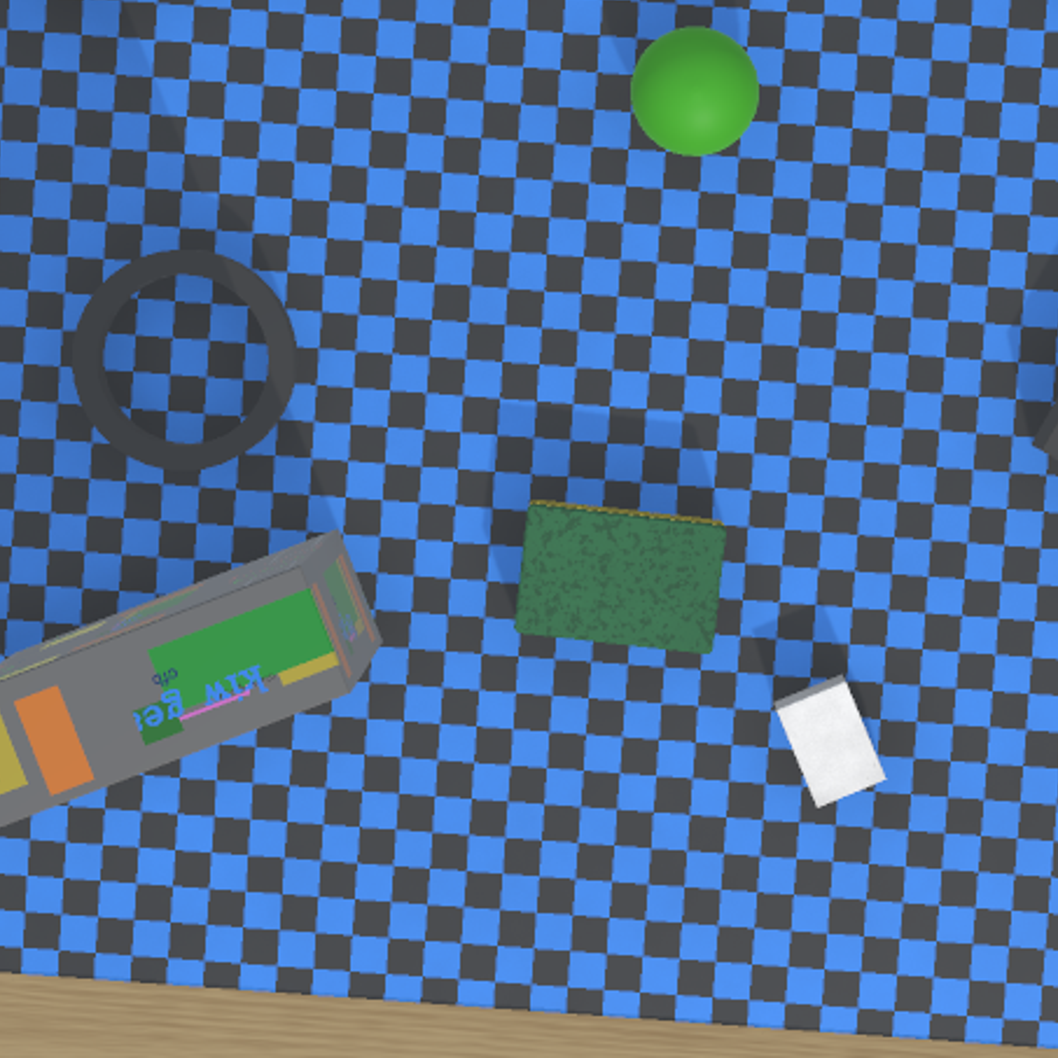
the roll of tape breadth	10 centimetres
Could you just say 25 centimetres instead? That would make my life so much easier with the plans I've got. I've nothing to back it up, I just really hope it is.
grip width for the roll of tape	10 centimetres
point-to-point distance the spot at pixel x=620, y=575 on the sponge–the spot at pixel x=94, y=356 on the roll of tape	25 centimetres
